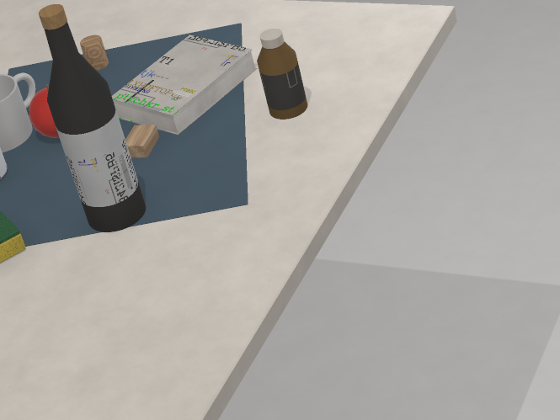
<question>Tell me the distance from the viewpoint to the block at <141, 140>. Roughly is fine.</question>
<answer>2.1m</answer>
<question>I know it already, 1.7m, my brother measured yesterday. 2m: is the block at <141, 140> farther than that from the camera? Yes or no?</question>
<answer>No</answer>
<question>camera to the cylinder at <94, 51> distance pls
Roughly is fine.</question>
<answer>1.9m</answer>
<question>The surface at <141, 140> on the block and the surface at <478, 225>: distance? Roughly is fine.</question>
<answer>1m</answer>
